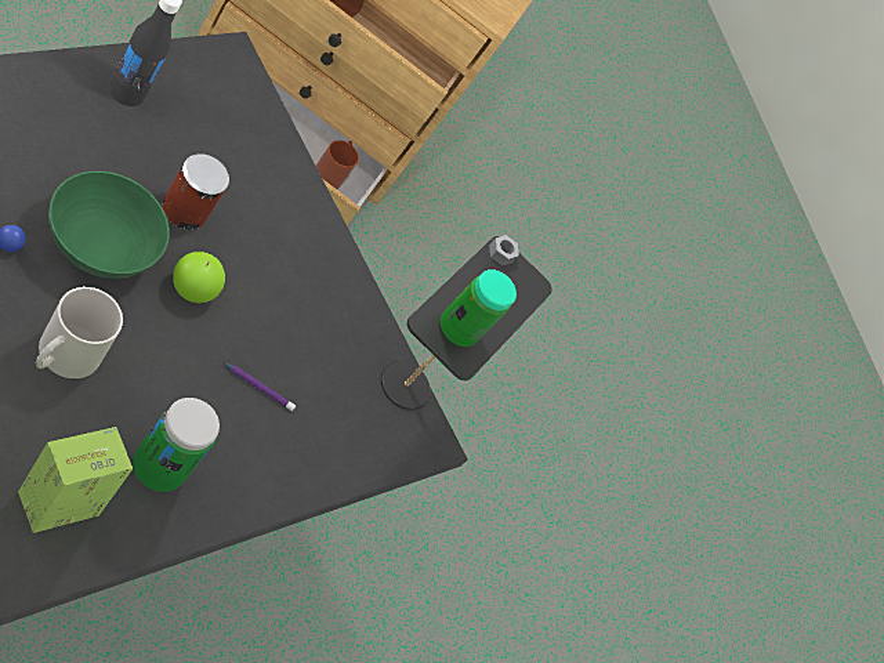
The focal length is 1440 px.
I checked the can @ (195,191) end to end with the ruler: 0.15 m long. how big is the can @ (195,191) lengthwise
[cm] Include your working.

True size ≈ 15.0 cm, as given
Answer: 15.0 cm
